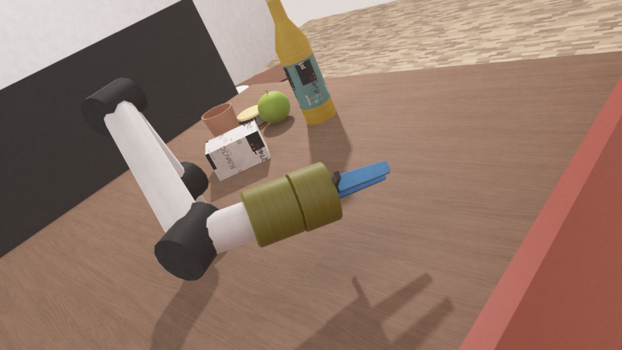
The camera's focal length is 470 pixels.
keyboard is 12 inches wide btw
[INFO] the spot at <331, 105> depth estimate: 42.5 inches
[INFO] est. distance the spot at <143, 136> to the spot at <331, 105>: 20.8 inches
